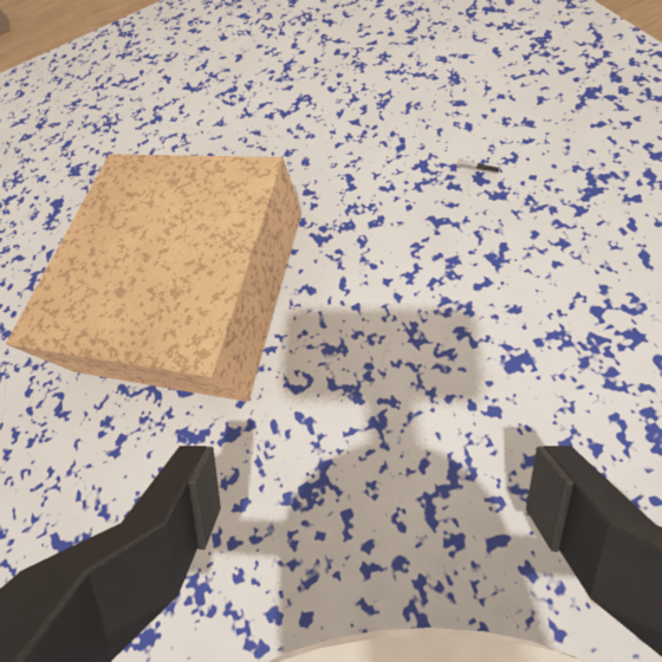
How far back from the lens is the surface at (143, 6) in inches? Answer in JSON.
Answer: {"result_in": 62.6}
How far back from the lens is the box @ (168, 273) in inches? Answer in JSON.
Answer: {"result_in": 6.1}
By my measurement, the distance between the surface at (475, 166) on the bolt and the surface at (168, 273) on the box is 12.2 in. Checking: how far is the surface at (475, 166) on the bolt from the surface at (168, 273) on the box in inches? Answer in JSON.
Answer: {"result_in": 12.2}
